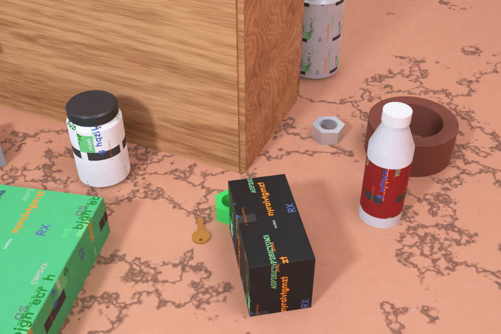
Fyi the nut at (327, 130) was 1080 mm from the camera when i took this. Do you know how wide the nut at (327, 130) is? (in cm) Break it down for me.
Distance ≈ 108.0 cm (as stated)
Endpoints: (311, 130), (344, 130)
Span in pixels = 344 - 311 = 33 px
Focal length ≈ 620 px
Actual span = distance × span in pixels / focal length = 108.0 × 33 / 620 = 5.7 cm
